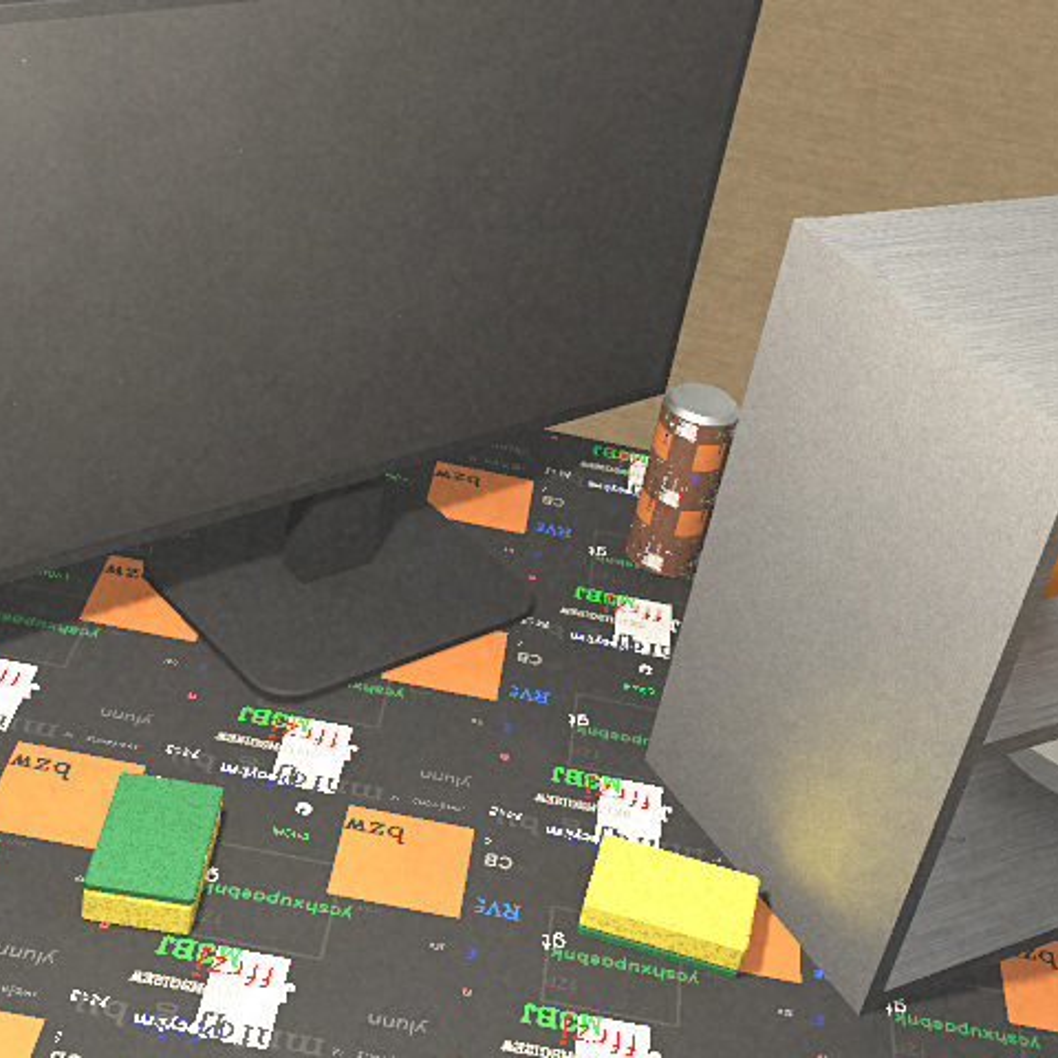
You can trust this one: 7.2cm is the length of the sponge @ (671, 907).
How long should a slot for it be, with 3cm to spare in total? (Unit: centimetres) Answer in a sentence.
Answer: Going by the figure you gave, it's 10.2cm.
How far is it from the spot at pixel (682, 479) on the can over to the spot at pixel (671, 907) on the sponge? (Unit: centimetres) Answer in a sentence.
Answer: The straight-line distance between the spot at pixel (682, 479) on the can and the spot at pixel (671, 907) on the sponge is 28.1cm.
